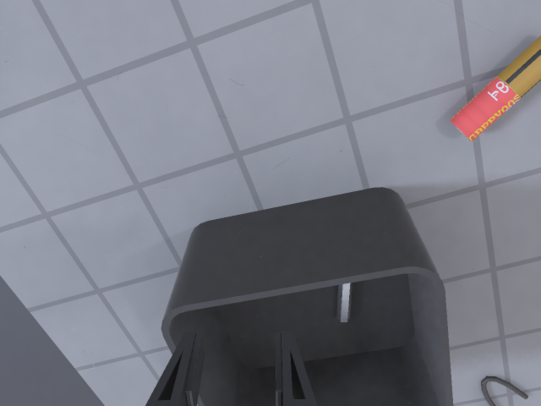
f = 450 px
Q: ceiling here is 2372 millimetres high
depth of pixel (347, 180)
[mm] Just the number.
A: 232
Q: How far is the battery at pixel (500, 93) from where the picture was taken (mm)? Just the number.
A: 194
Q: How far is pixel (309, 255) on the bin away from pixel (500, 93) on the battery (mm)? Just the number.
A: 109
